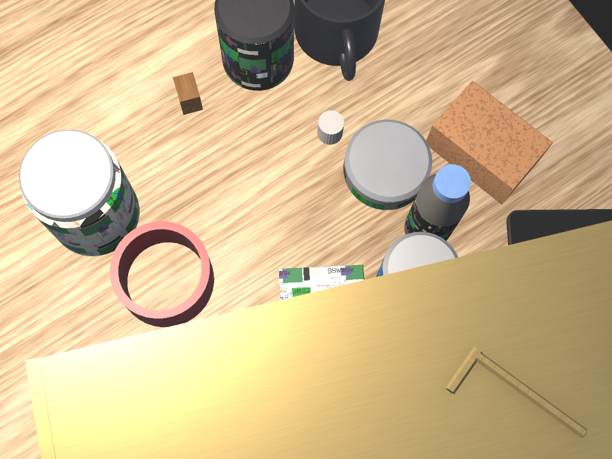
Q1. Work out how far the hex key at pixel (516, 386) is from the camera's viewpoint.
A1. Seen from the camera, the hex key at pixel (516, 386) lies at a depth of 511 mm.

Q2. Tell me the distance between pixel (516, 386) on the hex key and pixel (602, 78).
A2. Measured point to point, pixel (516, 386) on the hex key and pixel (602, 78) are 520 mm apart.

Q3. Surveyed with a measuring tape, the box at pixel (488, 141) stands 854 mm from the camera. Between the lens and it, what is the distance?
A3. Relative to the camera, the box at pixel (488, 141) sits at a depth of 854 mm.

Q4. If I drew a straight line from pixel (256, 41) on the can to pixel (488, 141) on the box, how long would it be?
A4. The direct distance between pixel (256, 41) on the can and pixel (488, 141) on the box works out to 239 mm.

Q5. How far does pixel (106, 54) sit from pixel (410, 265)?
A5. Going straight from pixel (410, 265) to pixel (106, 54) covers 404 mm.

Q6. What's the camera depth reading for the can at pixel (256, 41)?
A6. Seen from the camera, the can at pixel (256, 41) lies at a depth of 815 mm.

